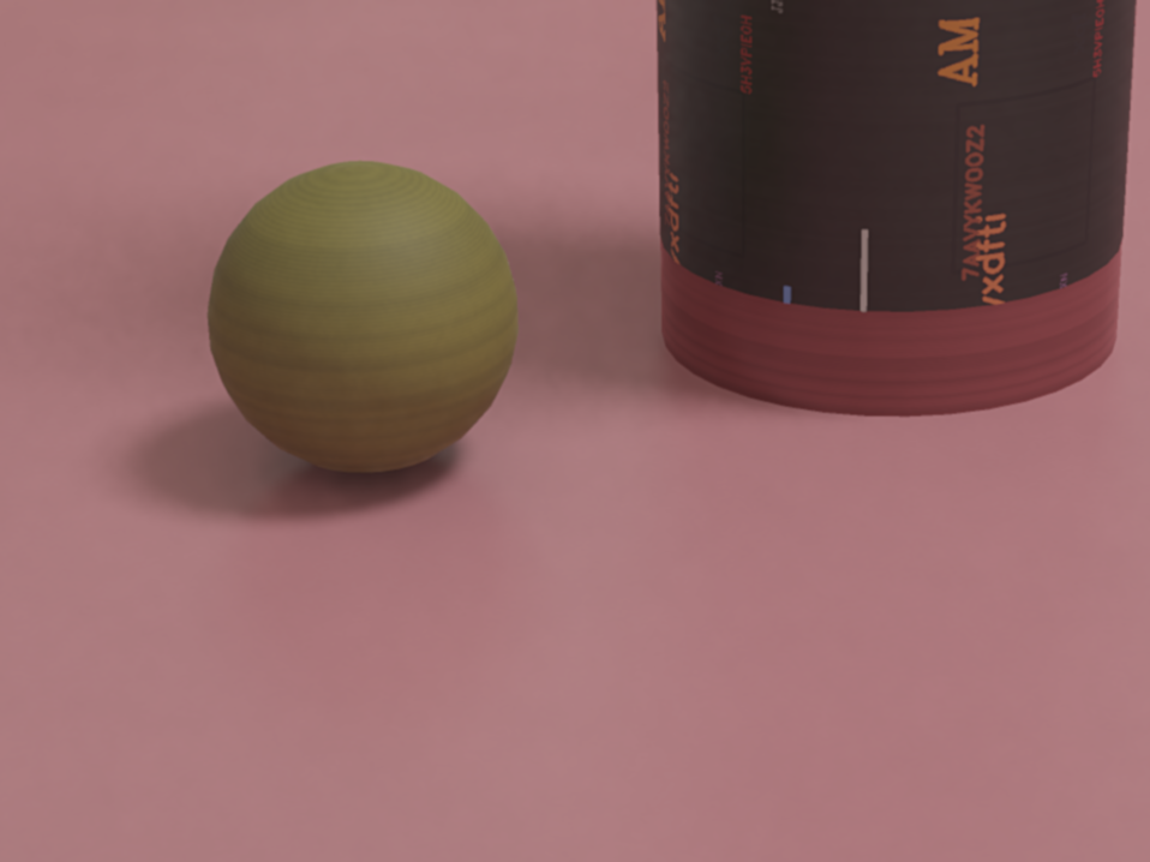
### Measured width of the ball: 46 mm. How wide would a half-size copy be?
That would be 23 mm.

